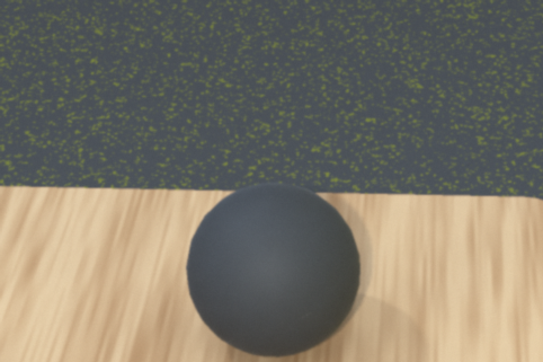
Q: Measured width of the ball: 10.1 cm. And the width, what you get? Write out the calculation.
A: Physical span = 10.1 cm (your figure)
No estimate is needed, so the answer is 10.1 cm.
